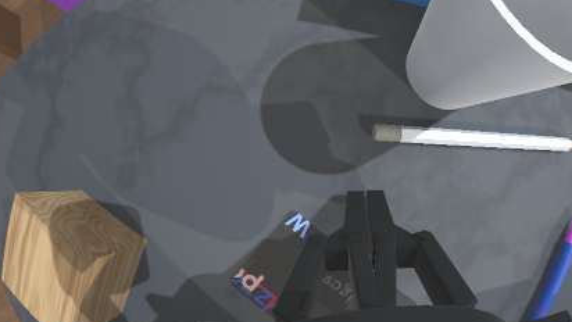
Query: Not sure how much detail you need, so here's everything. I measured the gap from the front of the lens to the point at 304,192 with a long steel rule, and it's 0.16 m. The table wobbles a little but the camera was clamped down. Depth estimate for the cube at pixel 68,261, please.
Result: About 0.115 m
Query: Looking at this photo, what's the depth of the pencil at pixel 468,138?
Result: About 0.144 m
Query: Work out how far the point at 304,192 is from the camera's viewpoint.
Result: 0.16 m
